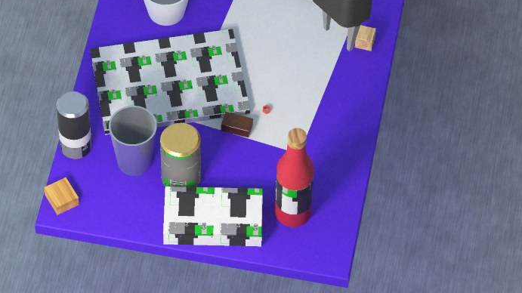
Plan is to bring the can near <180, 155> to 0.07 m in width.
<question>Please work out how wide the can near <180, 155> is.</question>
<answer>0.06 m</answer>
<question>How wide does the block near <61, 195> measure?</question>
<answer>0.05 m</answer>
